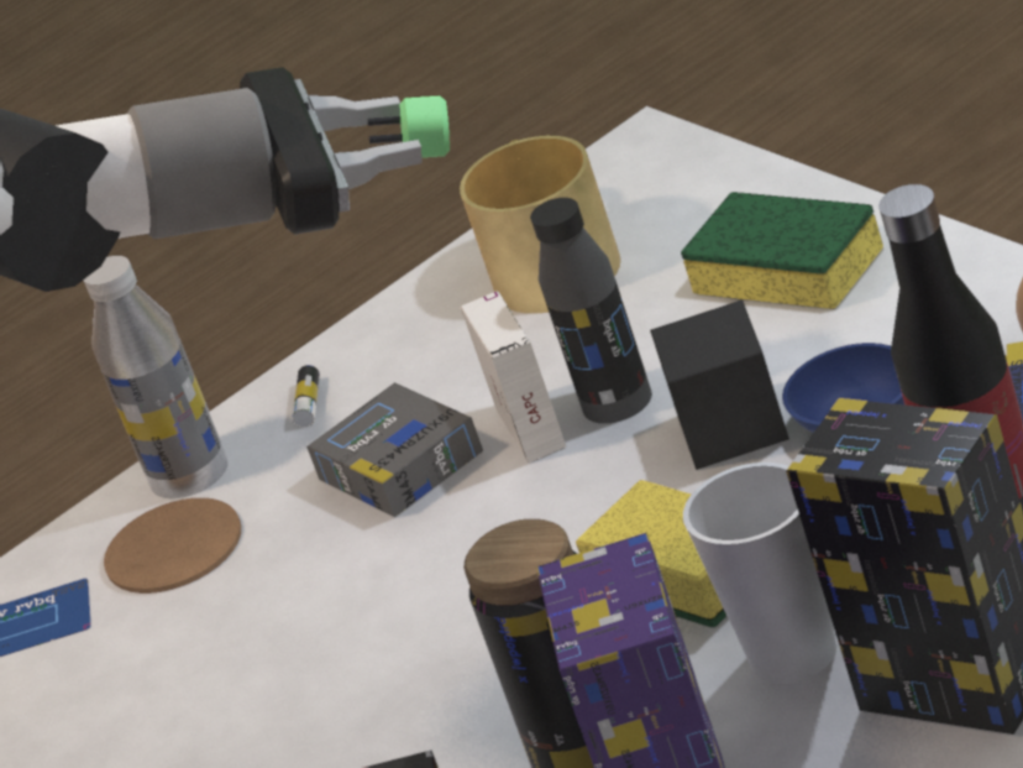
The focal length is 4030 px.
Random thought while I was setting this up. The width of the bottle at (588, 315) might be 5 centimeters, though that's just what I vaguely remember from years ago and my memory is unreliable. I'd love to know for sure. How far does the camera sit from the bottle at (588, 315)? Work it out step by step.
True size ≈ 4.3 cm
Edge pixels: (553, 321), (621, 298)
Size in pixels = √((621 - 553)² + (321 - 298)²) = 72 px
Depth = focal length × true size / size in pixels = 4030 × 4.3 / 72 = 240.7 cm
